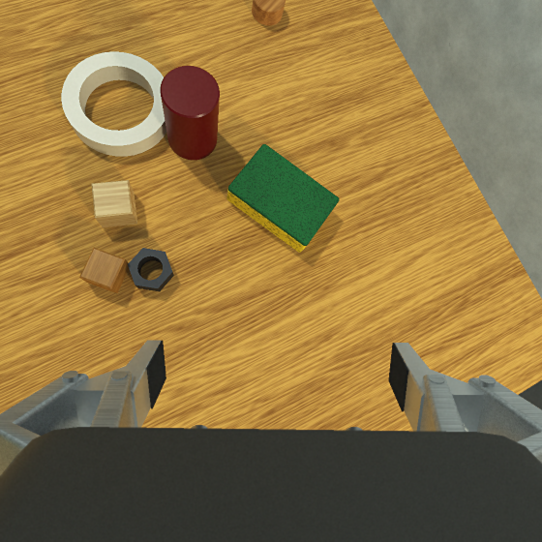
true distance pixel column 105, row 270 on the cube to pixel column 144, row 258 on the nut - 1.6 inches
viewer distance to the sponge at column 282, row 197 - 17.6 inches
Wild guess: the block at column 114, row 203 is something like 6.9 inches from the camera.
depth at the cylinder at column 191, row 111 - 15.4 inches
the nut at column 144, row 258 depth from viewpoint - 16.9 inches
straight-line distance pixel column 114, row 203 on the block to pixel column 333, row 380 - 11.3 inches
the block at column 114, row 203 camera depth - 16.4 inches
